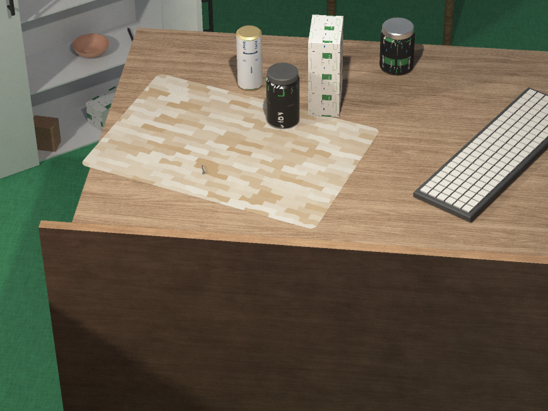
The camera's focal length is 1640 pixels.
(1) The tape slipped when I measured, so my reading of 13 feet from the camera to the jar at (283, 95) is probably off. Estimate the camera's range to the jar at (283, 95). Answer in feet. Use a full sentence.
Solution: Relative to the camera, the jar at (283, 95) sits at a depth of 10.8 feet.
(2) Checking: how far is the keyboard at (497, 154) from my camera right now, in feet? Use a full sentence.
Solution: The keyboard at (497, 154) sits 10.7 feet from the camera.
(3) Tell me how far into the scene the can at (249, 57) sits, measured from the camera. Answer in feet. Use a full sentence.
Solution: The distance between the lens and the can at (249, 57) is 11.2 feet.
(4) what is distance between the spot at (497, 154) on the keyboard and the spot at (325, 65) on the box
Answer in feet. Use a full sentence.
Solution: A string stretched from the spot at (497, 154) on the keyboard to the spot at (325, 65) on the box would measure 1.3 feet.
